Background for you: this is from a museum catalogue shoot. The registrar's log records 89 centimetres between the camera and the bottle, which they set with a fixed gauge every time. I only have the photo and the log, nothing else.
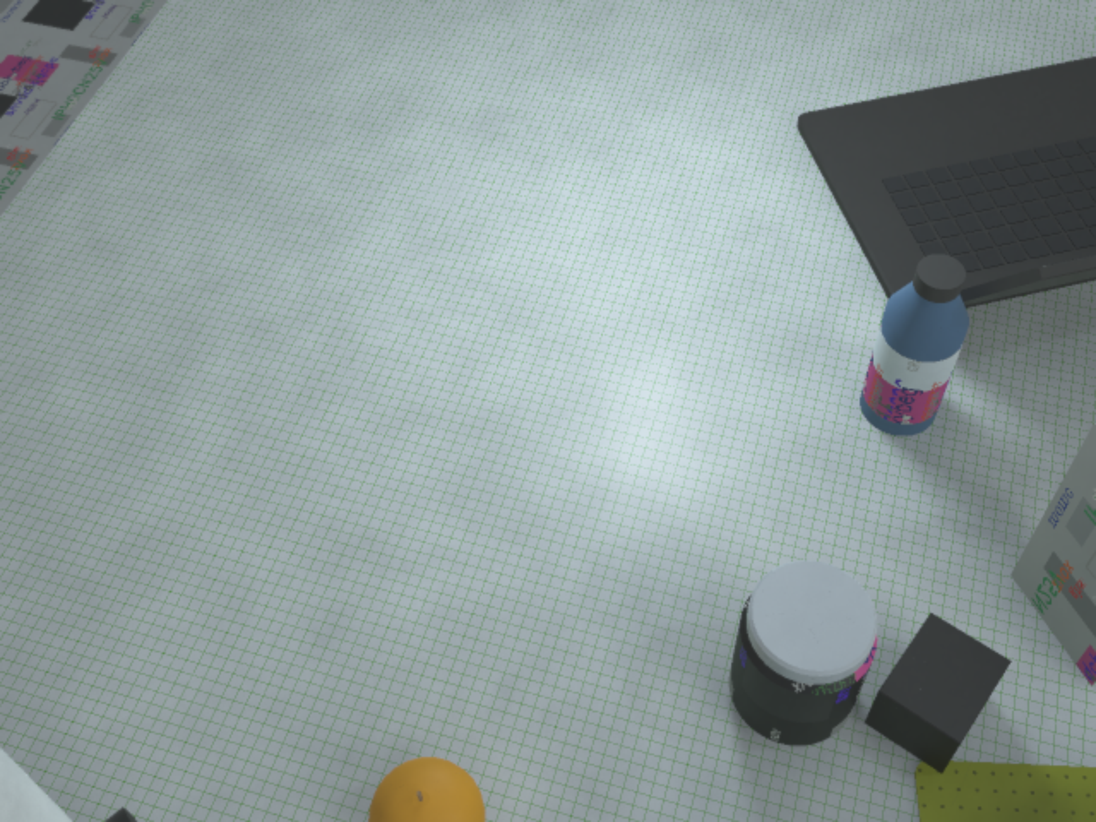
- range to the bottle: 89 centimetres
